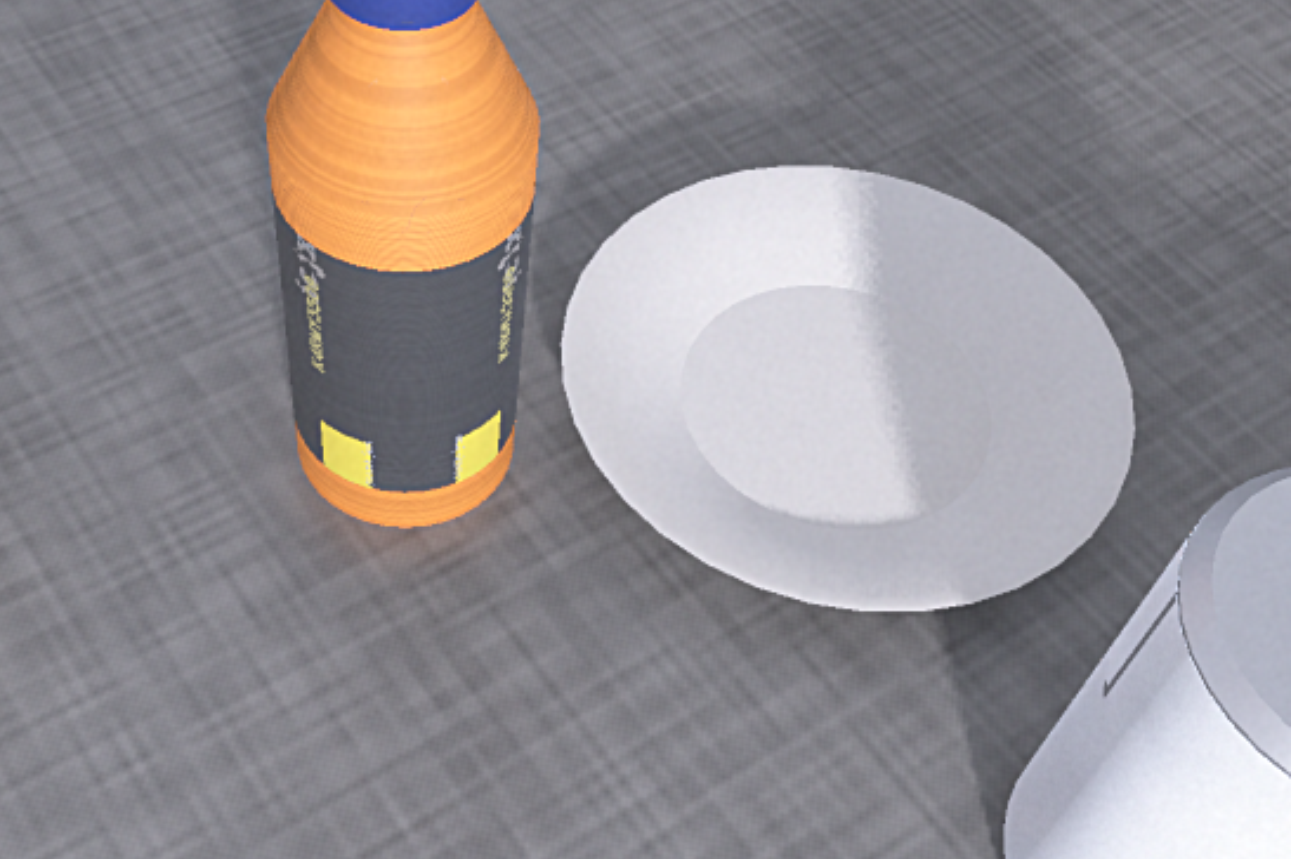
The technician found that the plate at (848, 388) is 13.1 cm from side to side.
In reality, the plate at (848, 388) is 13.1 cm wide.
